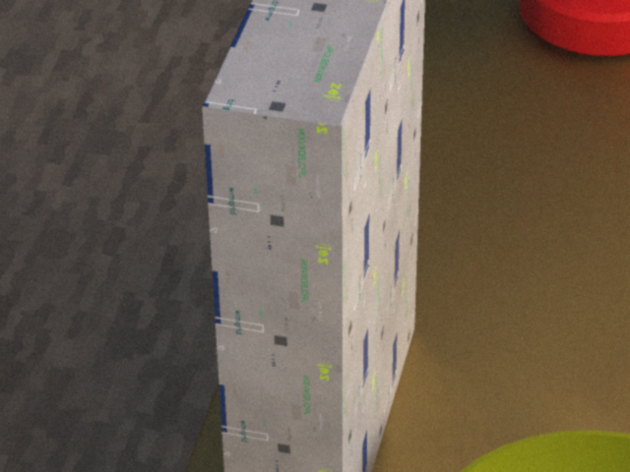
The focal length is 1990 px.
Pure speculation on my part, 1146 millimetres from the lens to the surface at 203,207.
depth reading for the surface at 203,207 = 2655 millimetres
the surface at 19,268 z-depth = 2569 millimetres
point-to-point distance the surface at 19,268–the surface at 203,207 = 261 millimetres
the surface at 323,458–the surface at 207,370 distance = 1471 millimetres
